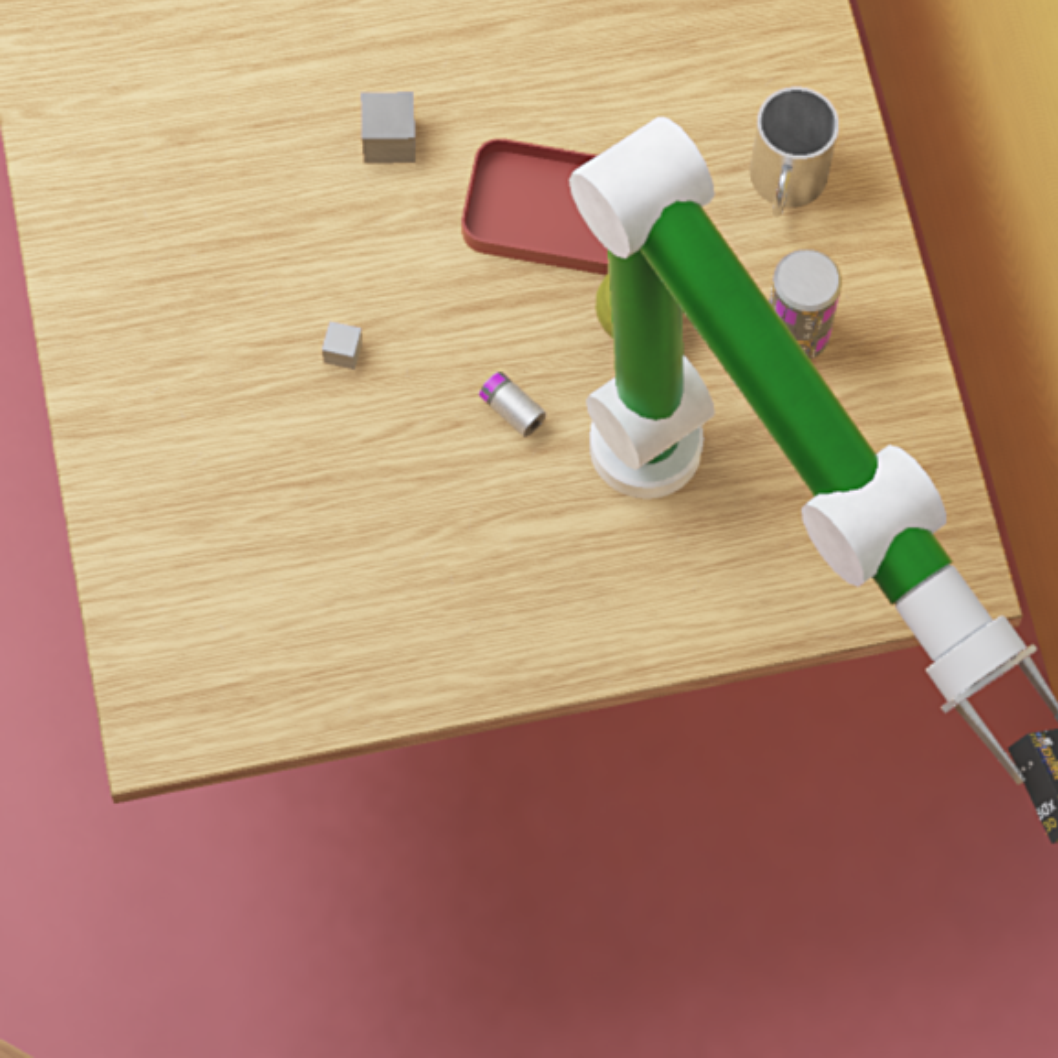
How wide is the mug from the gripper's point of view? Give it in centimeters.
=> 8
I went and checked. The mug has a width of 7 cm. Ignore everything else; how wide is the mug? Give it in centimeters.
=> 7
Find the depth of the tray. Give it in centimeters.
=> 282
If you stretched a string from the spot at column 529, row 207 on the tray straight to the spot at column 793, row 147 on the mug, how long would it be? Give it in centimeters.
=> 25
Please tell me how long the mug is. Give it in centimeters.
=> 11
